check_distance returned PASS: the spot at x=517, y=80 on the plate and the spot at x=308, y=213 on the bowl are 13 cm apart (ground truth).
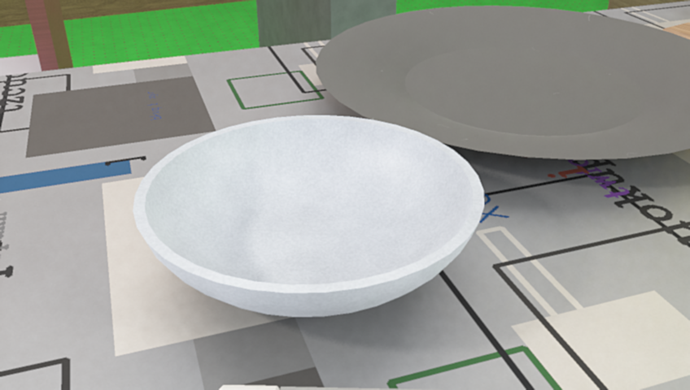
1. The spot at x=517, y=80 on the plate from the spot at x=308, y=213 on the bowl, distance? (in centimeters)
13 cm
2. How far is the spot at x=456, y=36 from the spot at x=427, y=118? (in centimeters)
10 cm
